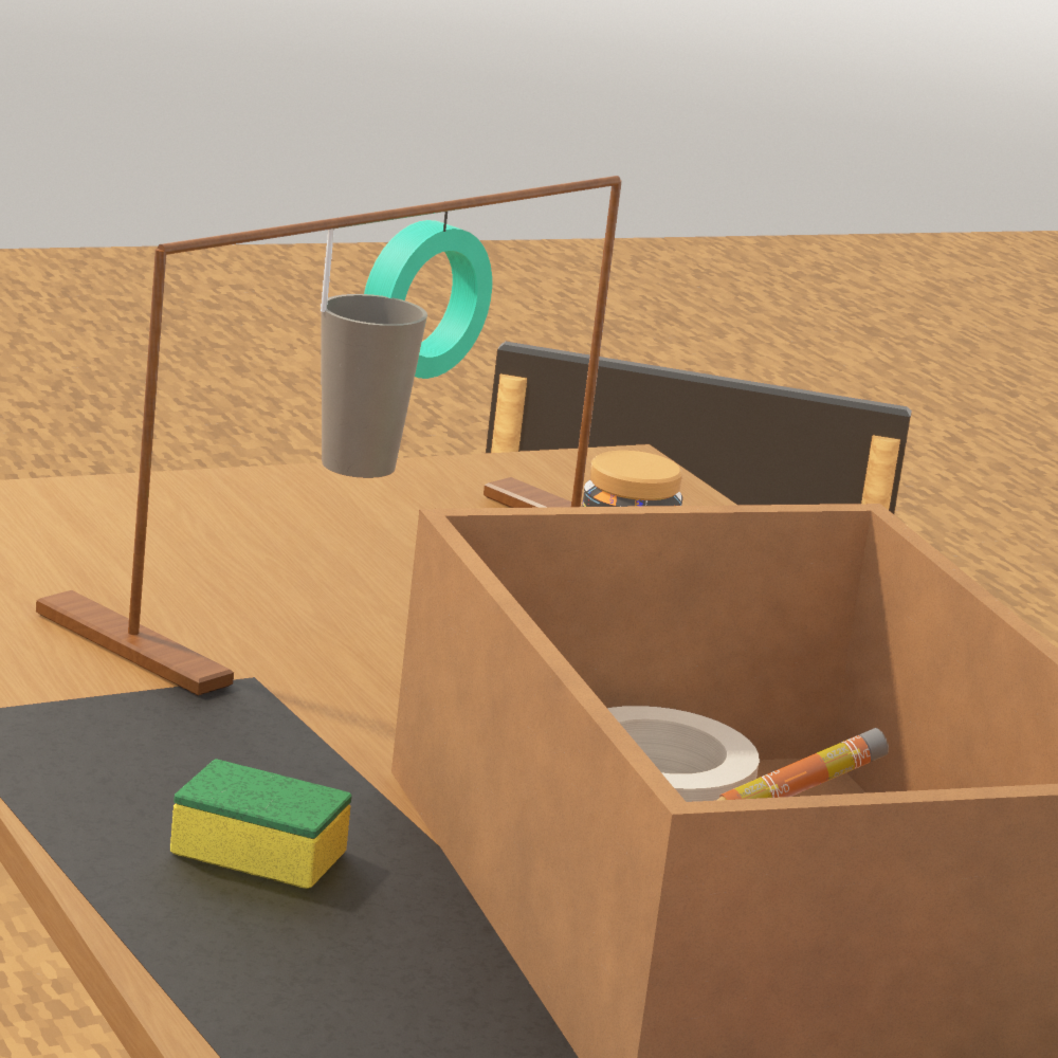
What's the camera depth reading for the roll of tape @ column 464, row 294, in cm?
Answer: 204 cm
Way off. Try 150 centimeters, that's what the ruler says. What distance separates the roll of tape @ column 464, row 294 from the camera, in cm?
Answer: 150 cm
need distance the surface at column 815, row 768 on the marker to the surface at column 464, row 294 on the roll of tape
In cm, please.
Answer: 40 cm
